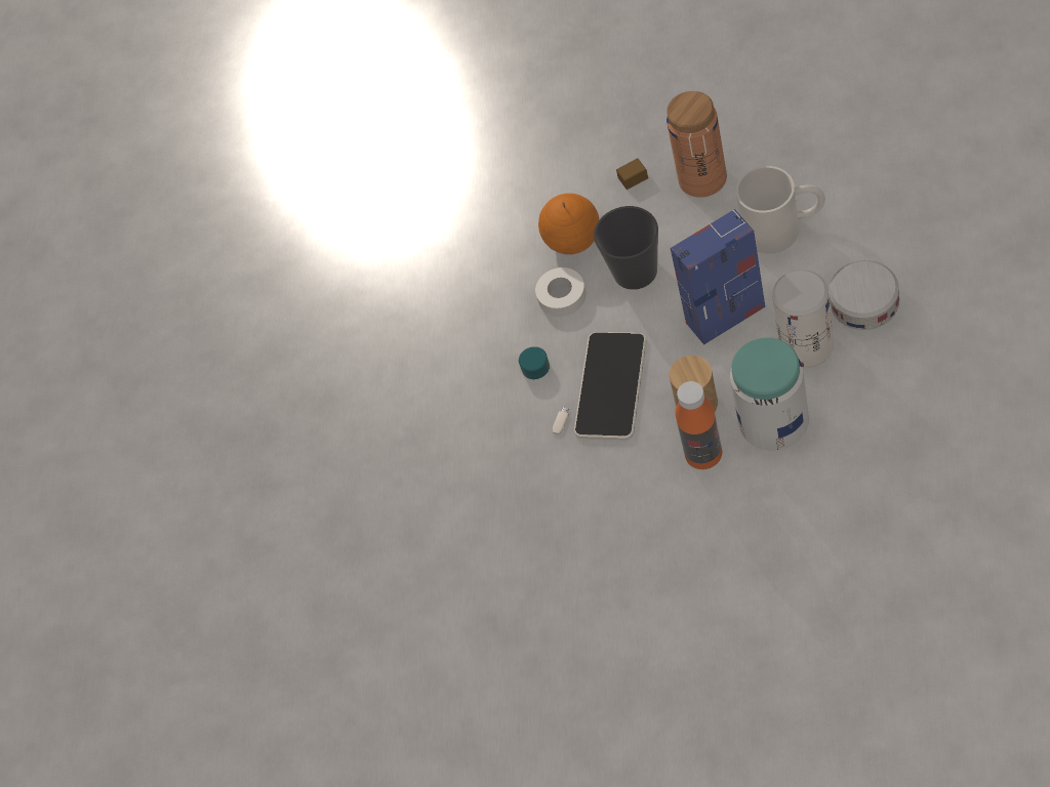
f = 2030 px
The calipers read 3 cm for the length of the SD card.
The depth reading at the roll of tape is 258 cm.
